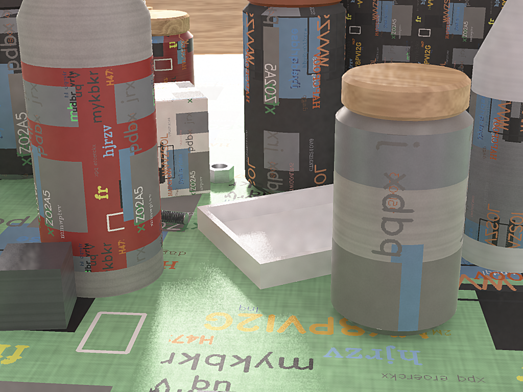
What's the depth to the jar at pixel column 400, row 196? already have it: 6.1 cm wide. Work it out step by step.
Actual size ≈ 6.1 cm (as stated)
Opposite edges: (333, 197), (465, 201)
Apparent size = √((465 − 333)² + (201 − 197)²) = 132 px
Focal length ≈ 800 px
Distance = focal length × actual size ÷ apparent size = 800 × 6.1 ÷ 132 = 37.0 cm
